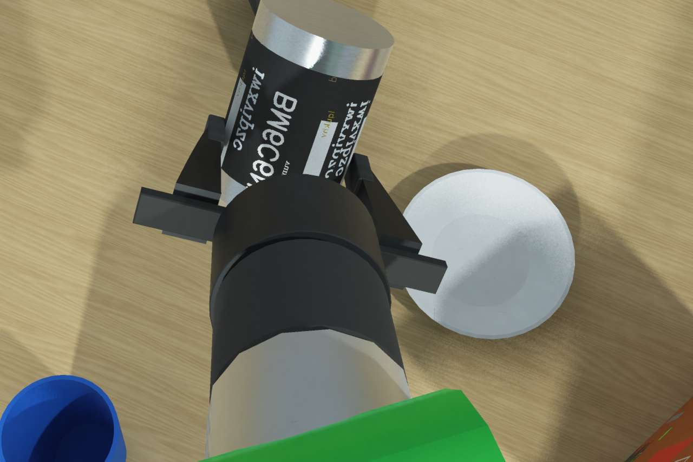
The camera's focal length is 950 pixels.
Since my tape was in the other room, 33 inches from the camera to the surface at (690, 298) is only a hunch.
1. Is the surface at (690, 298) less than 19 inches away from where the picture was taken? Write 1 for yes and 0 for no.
0
